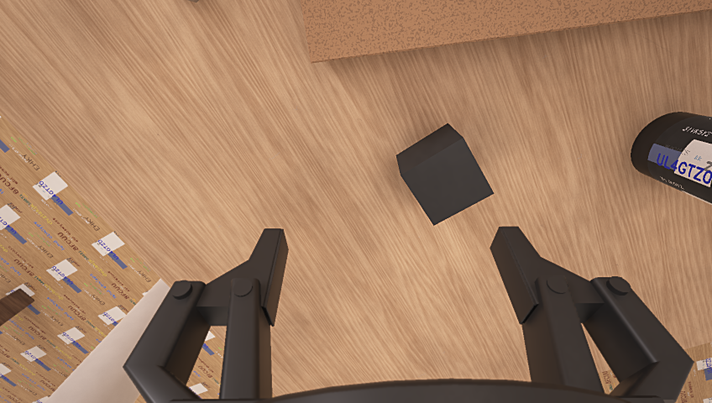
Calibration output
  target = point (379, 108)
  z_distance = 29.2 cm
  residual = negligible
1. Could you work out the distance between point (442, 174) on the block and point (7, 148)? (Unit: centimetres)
Taking depth into account, point (442, 174) on the block and point (7, 148) are 199.6 centimeters apart.
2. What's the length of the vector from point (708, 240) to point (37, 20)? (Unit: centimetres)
Measured in 3D, the distance from point (708, 240) to point (37, 20) is 67.3 centimeters.
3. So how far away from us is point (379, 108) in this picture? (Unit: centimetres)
Point (379, 108) has a depth from the camera of 29.2 centimeters.
